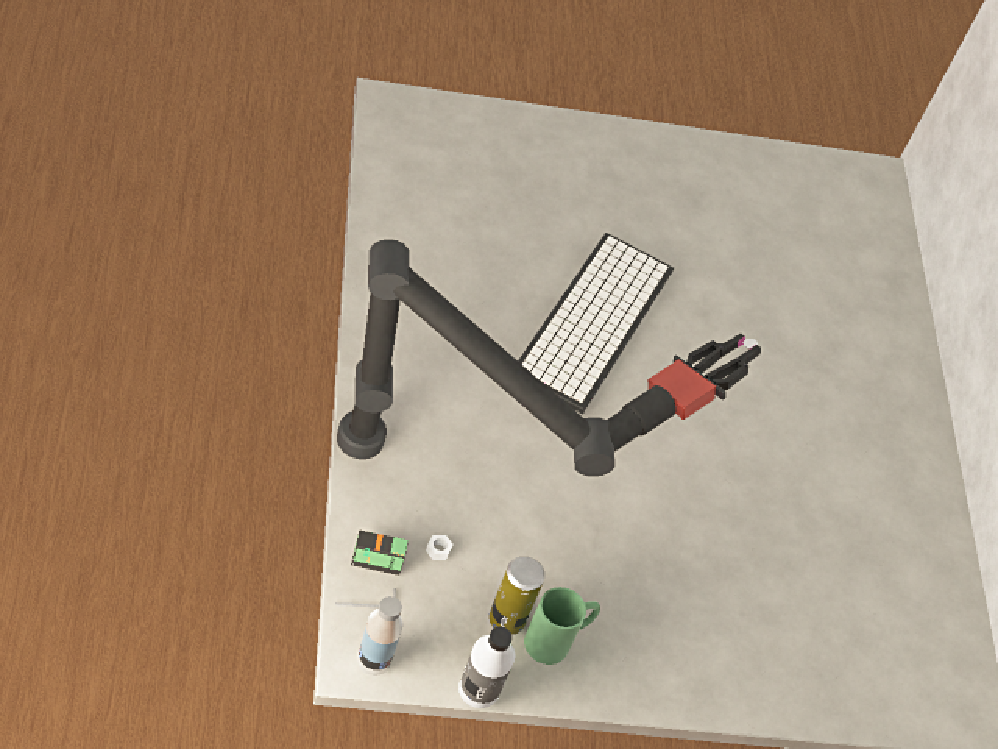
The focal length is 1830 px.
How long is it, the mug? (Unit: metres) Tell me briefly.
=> 0.11 metres or so.
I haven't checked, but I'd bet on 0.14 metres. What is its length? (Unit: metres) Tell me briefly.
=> I make the mug about 0.11 metres.
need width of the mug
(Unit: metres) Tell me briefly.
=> My estimate is 0.07 metres.
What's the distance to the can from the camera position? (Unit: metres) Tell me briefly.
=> It's roughly 2.48 metres from the lens.
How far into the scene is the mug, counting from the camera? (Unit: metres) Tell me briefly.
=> Maybe 2.58 metres.
